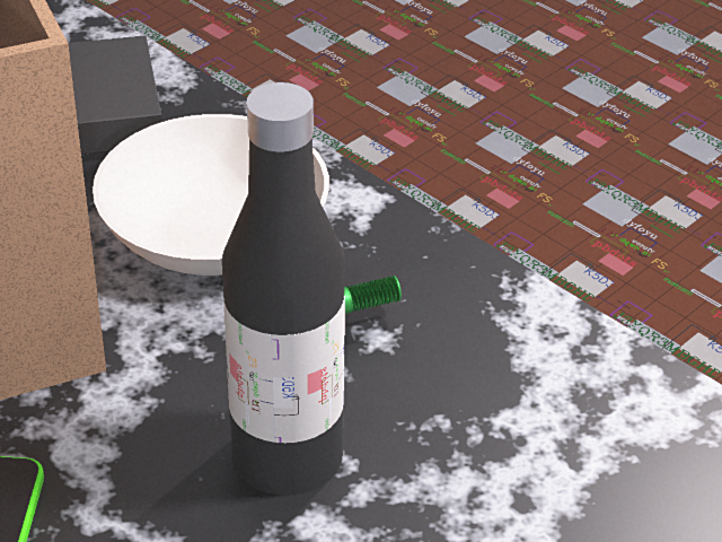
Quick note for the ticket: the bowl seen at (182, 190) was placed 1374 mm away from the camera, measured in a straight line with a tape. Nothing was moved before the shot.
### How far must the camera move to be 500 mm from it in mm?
874 mm

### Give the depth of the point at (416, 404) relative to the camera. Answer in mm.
1207 mm

